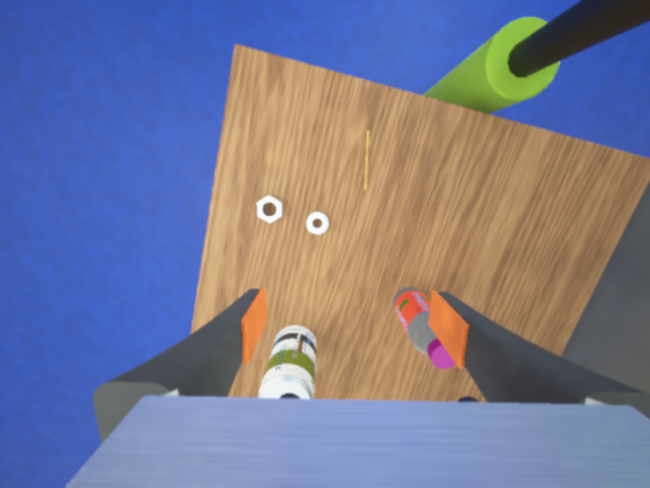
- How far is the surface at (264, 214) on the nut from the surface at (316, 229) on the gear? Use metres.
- 0.075 m
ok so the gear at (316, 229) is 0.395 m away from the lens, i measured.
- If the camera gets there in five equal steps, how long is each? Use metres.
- 0.079 m
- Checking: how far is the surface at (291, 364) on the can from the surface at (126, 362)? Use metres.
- 1.536 m
